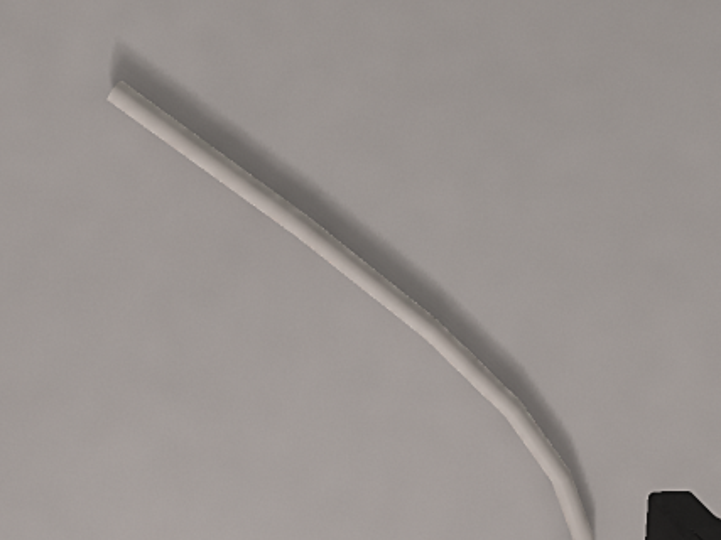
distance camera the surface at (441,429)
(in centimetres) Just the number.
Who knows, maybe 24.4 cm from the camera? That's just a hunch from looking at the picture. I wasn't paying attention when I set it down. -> 18.9
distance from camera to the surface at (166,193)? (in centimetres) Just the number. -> 17.2
